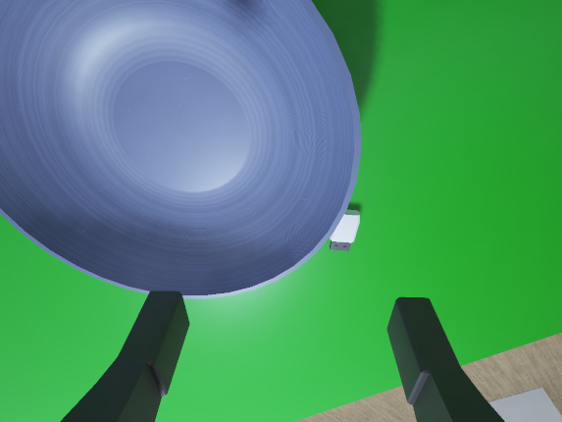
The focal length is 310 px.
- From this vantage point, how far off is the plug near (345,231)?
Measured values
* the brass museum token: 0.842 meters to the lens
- 0.209 meters
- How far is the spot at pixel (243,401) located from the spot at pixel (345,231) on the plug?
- 0.281 meters
